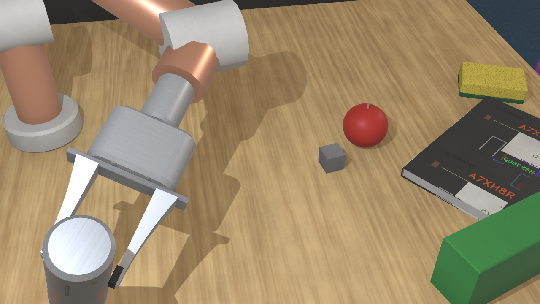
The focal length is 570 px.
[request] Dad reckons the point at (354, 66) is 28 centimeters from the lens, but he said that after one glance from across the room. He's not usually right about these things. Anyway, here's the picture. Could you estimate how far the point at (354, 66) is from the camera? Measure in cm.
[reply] 95 centimeters from the camera.
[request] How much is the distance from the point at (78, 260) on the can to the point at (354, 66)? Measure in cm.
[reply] approx 63.5 centimeters
